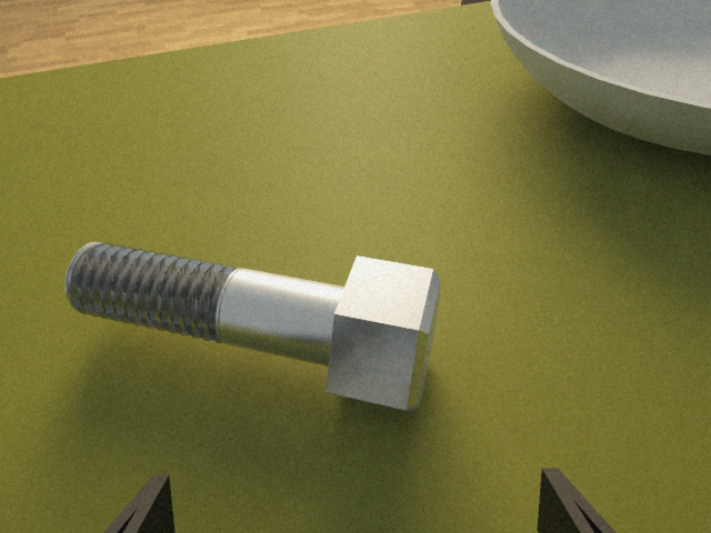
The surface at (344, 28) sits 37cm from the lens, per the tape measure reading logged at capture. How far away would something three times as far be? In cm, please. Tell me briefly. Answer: It works out to 111cm.
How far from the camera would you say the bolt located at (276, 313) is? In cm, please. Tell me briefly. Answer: Depth: 14.4cm.
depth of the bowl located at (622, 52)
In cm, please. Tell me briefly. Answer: 31.9cm.
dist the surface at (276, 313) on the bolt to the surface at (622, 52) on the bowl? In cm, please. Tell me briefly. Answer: I get 29.1cm.
